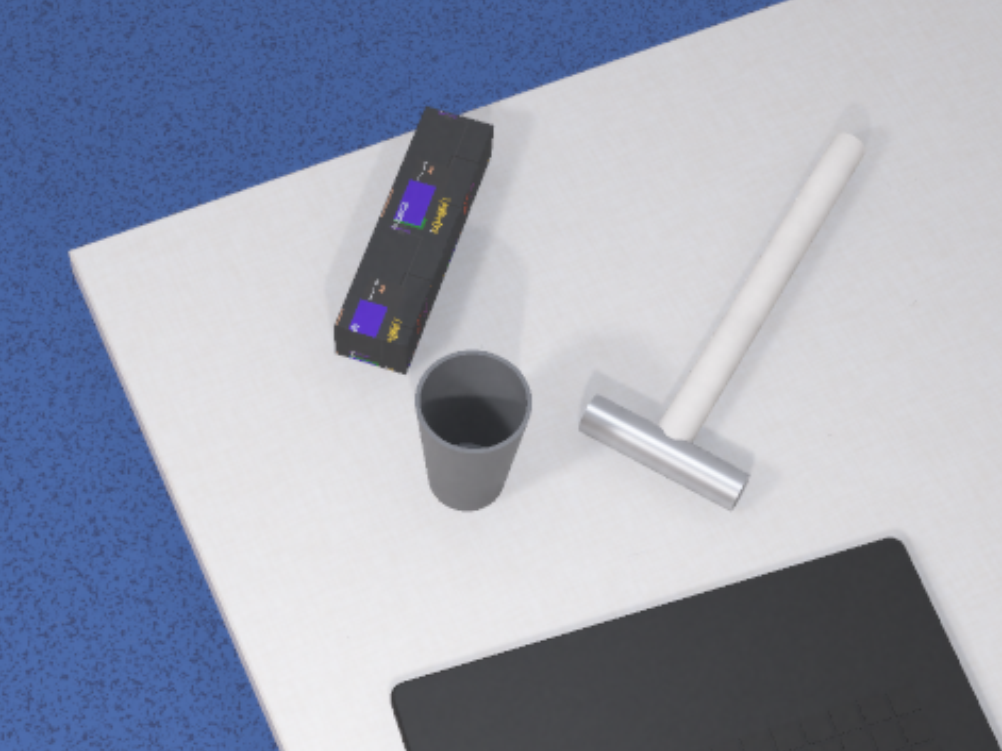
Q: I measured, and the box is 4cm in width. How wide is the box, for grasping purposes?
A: 4cm.
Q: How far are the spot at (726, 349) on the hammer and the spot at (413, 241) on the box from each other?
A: 16cm.
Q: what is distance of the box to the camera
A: 105cm.
